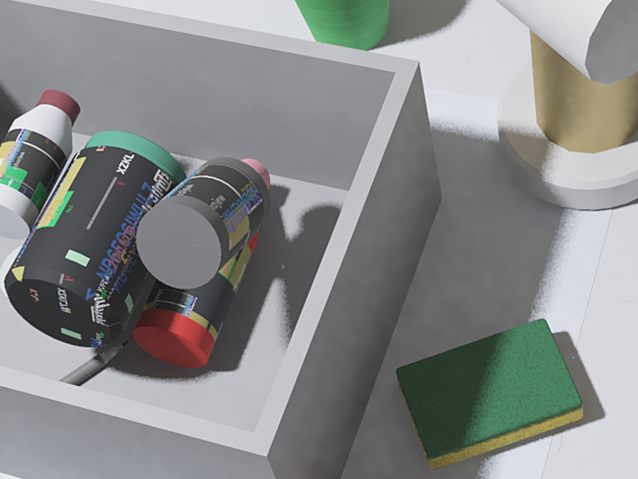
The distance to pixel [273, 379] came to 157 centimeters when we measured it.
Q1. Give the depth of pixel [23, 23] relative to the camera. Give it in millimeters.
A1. 1605

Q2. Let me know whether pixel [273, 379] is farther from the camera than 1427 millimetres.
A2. yes

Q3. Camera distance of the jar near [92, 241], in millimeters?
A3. 1475

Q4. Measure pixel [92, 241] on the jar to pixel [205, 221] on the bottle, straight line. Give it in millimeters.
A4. 122

